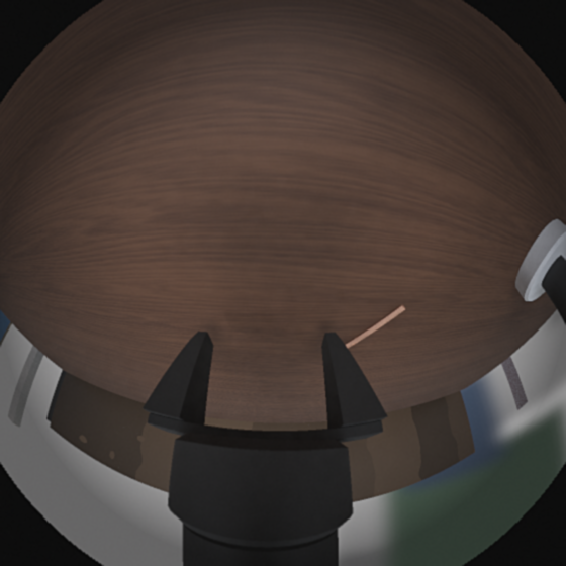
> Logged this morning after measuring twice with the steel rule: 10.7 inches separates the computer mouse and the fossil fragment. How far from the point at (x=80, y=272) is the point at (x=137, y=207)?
3.6 inches.
